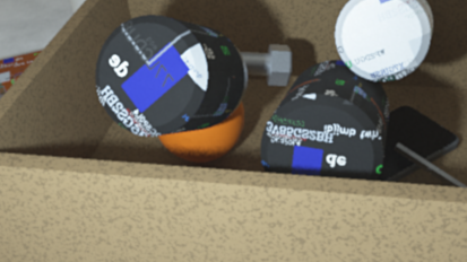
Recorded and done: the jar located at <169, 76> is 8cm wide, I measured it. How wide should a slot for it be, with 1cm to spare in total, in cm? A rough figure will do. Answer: 9cm
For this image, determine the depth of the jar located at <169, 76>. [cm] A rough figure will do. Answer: 51cm
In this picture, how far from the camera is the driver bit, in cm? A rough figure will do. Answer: 62cm
